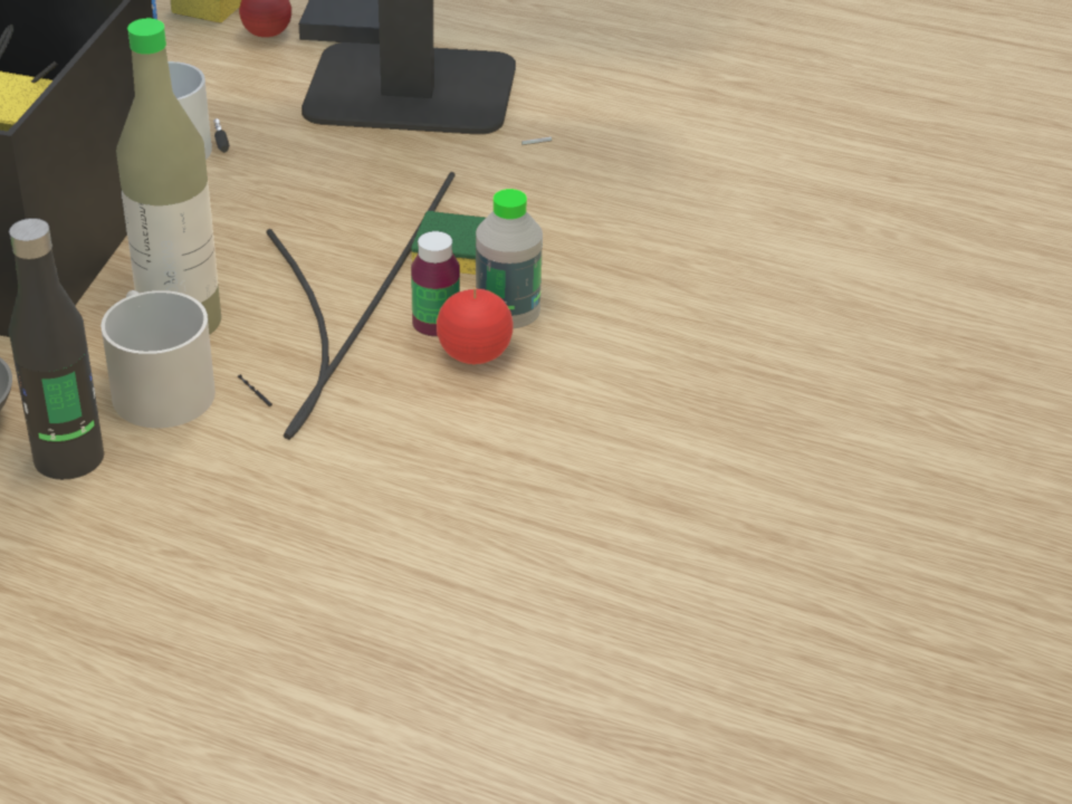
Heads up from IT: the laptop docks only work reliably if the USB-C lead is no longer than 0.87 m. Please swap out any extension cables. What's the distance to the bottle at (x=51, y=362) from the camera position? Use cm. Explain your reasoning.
Physical size ≈ 5.9 cm
Endpoints: (12, 355), (86, 342)
Apparent size = √((86 - 12)² + (355 - 342)²) = 75 px
Focal length ≈ 1880 px
Depth = focal length · physical size / apparent size = 1880 · 5.9 / 75 = 147.9 cm
